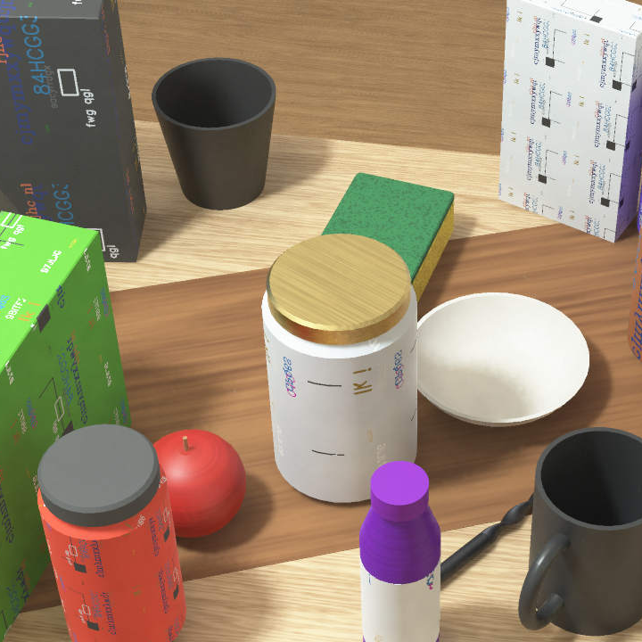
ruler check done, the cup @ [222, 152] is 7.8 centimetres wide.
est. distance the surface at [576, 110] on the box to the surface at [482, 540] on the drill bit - 32.4 centimetres
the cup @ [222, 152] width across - 7.8 centimetres
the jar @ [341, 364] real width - 8.6 centimetres
